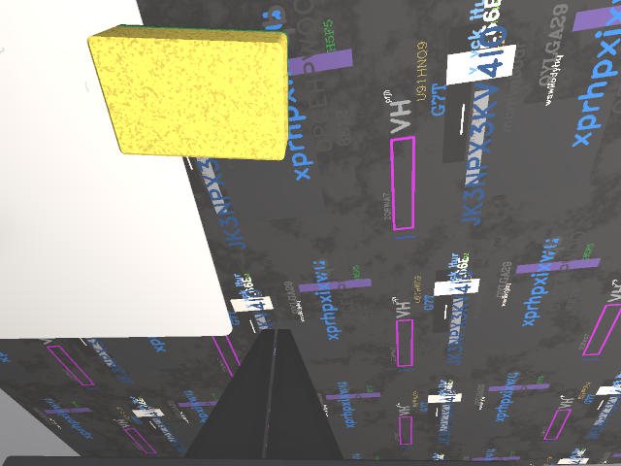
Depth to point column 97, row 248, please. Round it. About 30 centimeters.
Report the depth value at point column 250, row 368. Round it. About 12 centimeters.
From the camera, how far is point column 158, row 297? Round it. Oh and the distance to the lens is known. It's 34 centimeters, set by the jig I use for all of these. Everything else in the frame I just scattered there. 34 centimeters.
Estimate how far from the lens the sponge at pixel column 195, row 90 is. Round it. About 19 centimeters.
